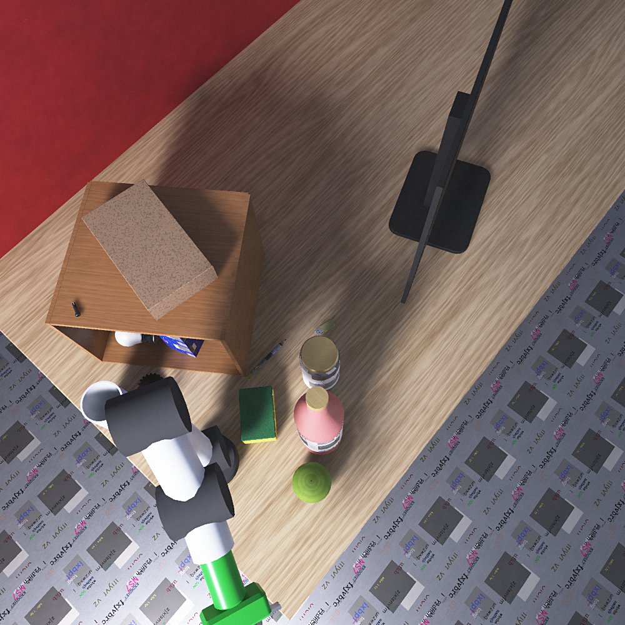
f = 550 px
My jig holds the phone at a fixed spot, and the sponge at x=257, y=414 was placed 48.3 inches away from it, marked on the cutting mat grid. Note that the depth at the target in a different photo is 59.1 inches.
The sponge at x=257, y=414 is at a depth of 48.3 inches.
